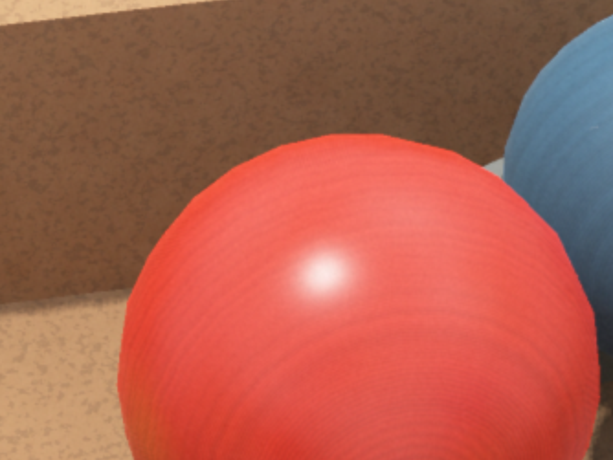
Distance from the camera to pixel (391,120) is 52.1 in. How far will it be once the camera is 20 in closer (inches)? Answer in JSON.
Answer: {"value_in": 32.1}
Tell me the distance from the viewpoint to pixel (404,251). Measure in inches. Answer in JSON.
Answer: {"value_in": 44.3}
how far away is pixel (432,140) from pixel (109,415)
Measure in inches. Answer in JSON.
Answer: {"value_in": 4.2}
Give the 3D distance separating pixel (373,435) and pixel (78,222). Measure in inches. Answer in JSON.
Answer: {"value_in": 8.8}
